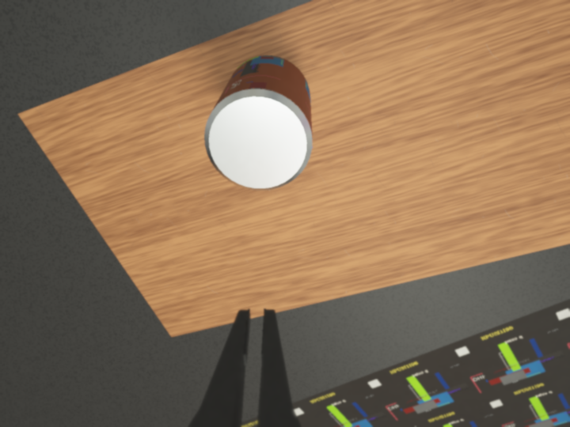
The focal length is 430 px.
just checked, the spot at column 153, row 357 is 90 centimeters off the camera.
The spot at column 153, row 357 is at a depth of 90 centimeters.
